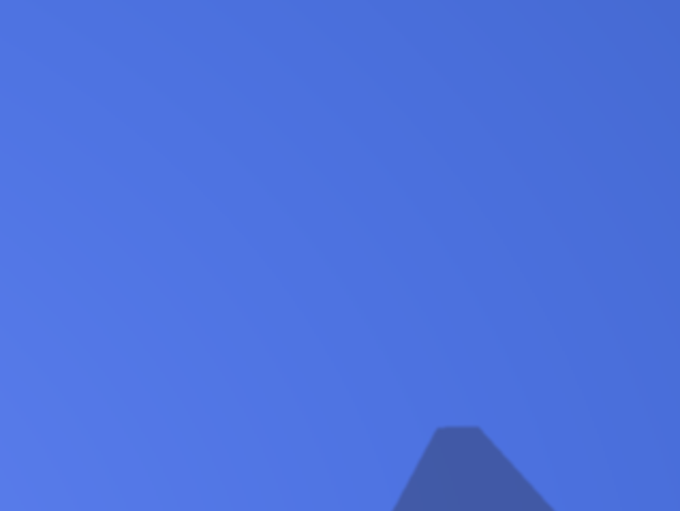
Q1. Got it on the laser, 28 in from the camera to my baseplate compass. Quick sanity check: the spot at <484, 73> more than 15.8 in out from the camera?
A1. No

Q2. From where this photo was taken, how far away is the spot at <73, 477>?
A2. ~8.2 in

